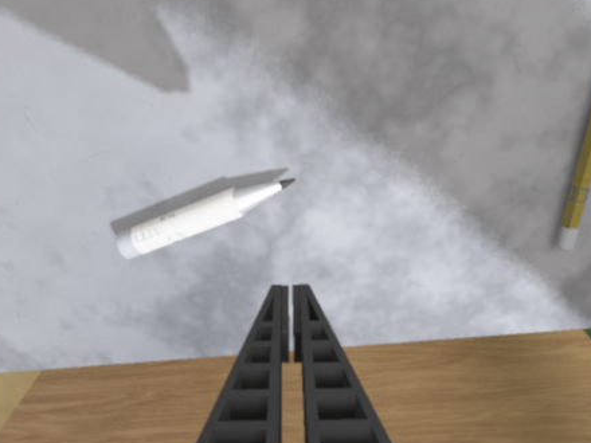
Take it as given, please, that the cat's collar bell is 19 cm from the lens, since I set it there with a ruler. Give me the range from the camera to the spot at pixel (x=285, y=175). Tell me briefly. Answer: It's about 23.5 cm away.
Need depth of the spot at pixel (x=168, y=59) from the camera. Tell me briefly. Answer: I'd say 21.4 cm.
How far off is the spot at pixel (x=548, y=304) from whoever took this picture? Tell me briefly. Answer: It's roughly 26.3 cm from the lens.
